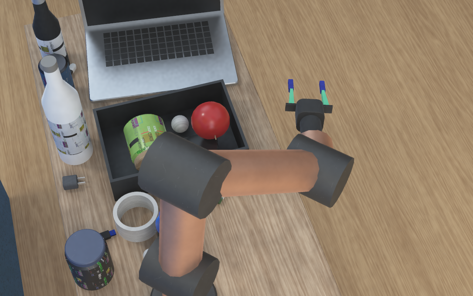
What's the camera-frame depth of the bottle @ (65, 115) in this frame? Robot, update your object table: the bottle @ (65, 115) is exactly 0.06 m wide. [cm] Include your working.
Actual size ≈ 6.0 cm (as stated)
Edges: (46, 115), (81, 104)
Apparent size = √((81 − 46)² + (115 − 104)²) = 37 px
Focal length ≈ 750 px
Depth = focal length × actual size ÷ apparent size = 750 × 6.0 ÷ 37 = 121.6 cm
